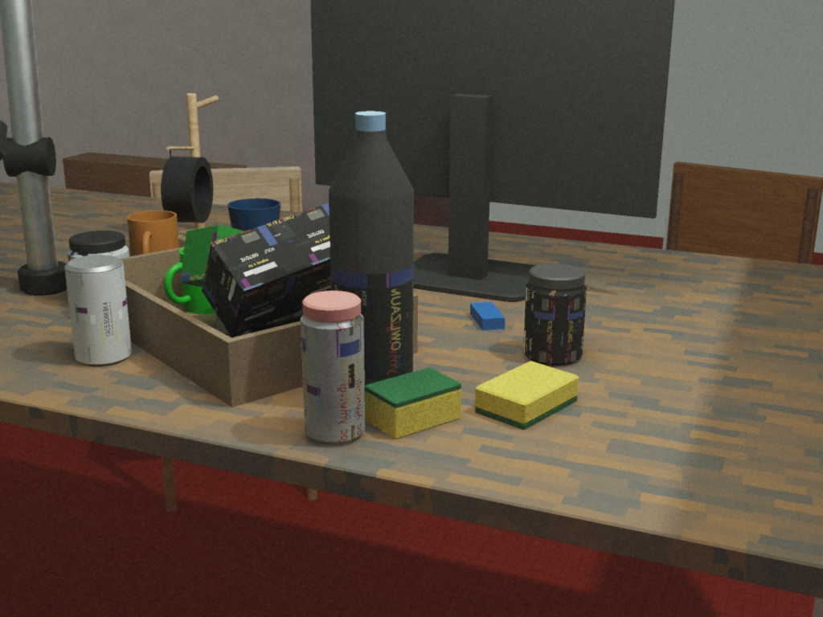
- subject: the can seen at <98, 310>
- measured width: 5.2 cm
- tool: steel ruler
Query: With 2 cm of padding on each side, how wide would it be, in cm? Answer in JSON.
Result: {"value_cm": 9.2}
